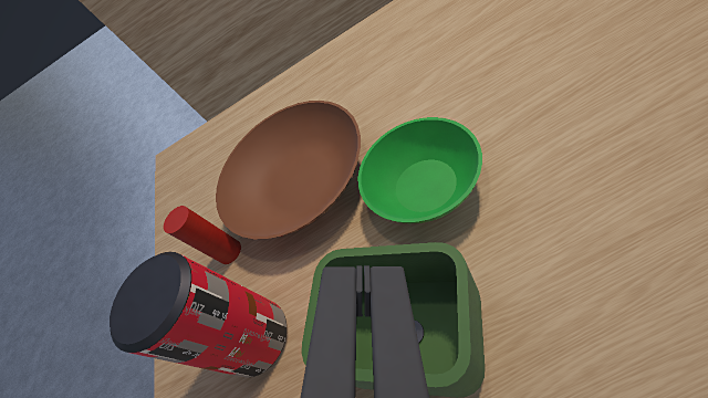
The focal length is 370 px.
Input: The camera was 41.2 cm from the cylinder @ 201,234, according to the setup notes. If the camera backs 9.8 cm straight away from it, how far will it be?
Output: 51 cm
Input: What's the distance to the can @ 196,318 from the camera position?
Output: Approx. 27.6 cm
